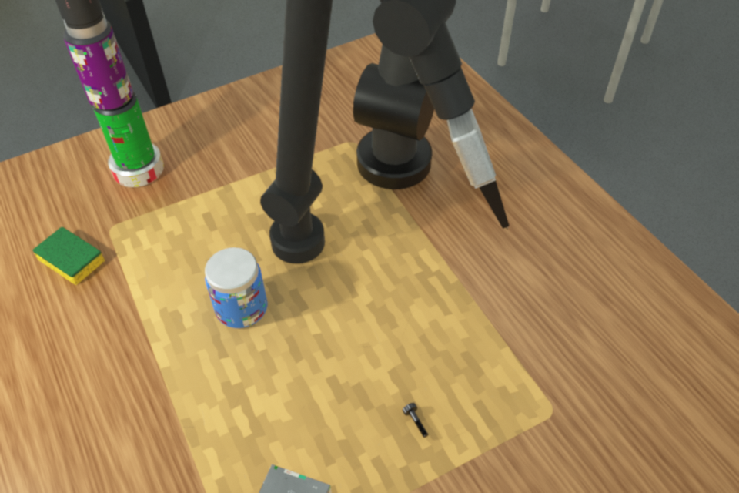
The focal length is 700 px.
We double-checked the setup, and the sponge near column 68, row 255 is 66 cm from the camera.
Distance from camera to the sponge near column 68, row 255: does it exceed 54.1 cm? Yes
